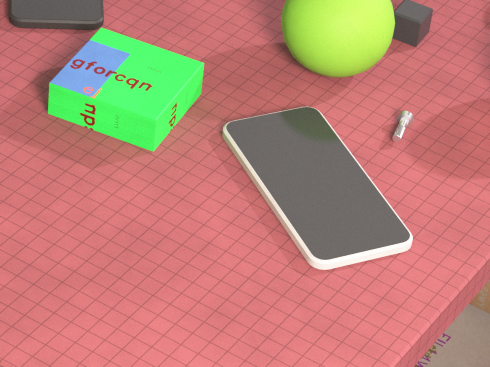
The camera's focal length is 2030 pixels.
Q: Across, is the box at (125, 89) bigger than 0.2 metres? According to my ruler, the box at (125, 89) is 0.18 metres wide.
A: Nope
